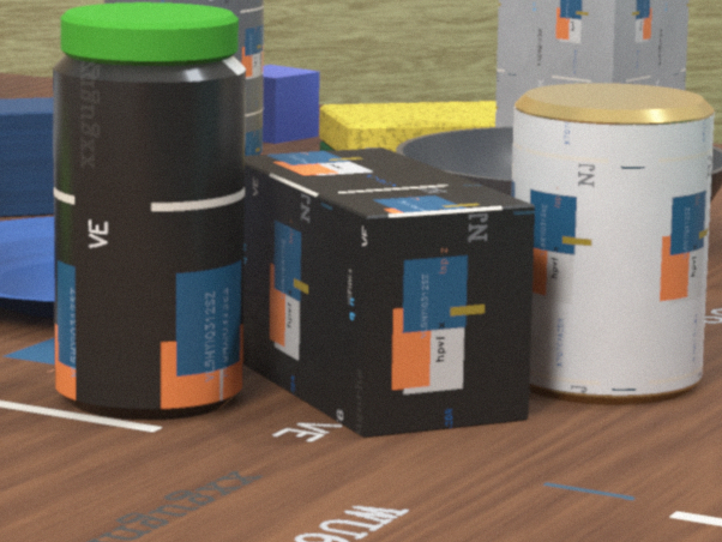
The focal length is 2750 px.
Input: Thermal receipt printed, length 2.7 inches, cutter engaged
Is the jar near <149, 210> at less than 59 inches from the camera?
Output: yes
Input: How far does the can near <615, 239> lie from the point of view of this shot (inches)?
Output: 39.2
